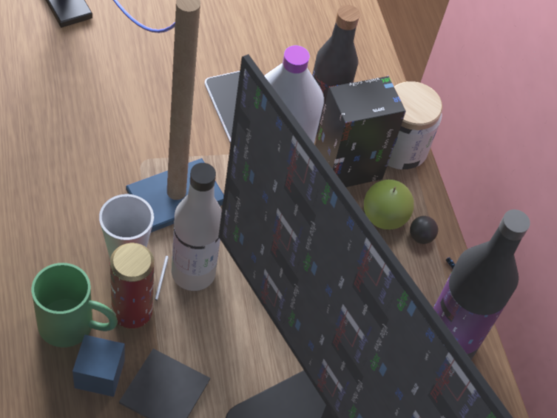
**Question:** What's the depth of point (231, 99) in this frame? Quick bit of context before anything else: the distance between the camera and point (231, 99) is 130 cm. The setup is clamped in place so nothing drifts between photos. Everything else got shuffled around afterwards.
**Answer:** 130 cm

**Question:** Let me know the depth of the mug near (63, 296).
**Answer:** Roughly 112.3 cm

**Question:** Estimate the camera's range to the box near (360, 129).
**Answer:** Roughly 115.8 cm

